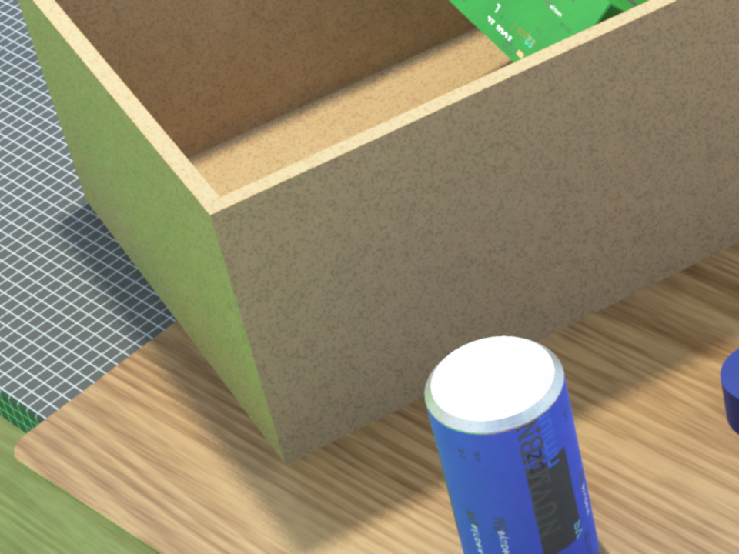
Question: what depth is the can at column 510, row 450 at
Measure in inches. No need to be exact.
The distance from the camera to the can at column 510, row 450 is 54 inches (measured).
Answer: 54 inches

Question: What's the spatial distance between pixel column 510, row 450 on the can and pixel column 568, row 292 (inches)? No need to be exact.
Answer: 10 inches

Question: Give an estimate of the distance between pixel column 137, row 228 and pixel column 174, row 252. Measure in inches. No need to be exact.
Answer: 4 inches

